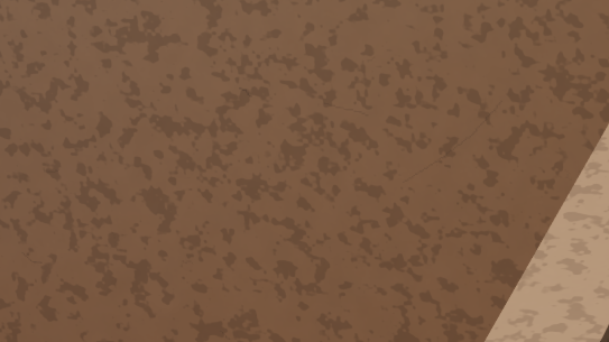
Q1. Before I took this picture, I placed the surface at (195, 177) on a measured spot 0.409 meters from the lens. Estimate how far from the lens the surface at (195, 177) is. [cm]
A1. 40.9 centimetres

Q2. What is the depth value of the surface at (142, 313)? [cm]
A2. 42.2 centimetres

